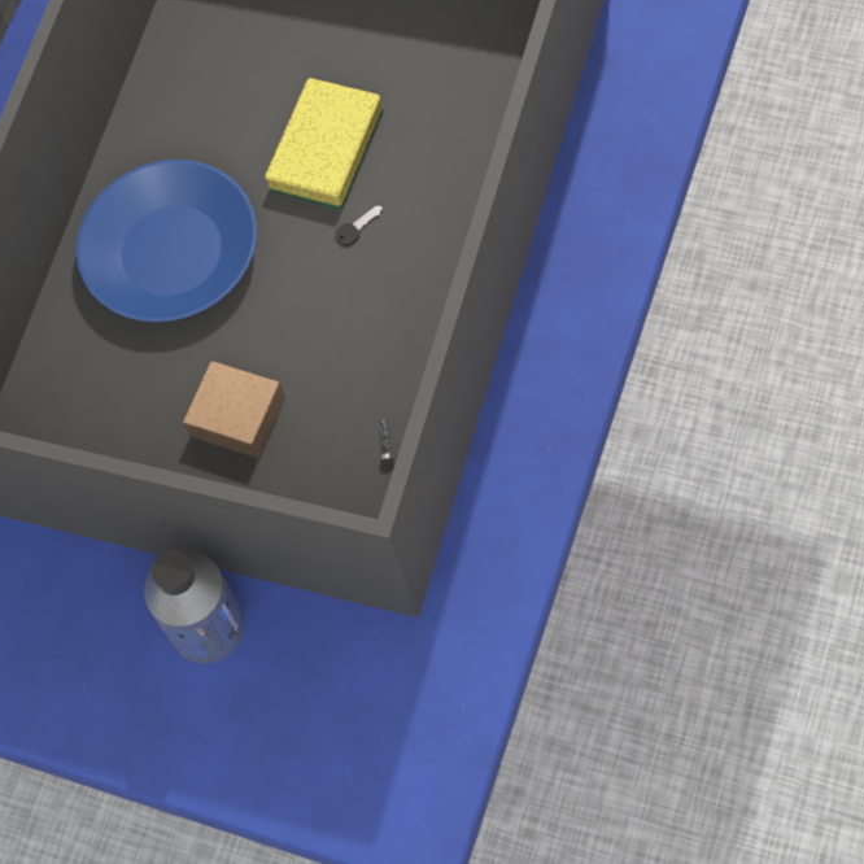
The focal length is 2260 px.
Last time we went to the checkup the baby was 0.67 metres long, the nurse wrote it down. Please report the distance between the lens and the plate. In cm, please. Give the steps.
Actual size ≈ 15.2 cm
Edge pixels: (103, 304), (230, 176)
Size in pixels = sqrt((230 - 103)^2 + (304 - 176)^2) = 180 px
Depth = focal length * actual size / size in pixels = 2260 * 15.2 / 180 = 190.8 cm
